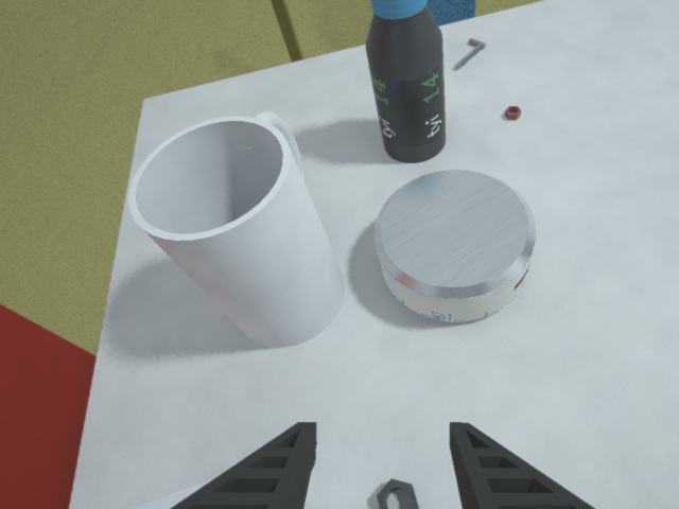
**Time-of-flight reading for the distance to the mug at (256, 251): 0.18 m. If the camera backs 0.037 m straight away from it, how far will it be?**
0.217 m

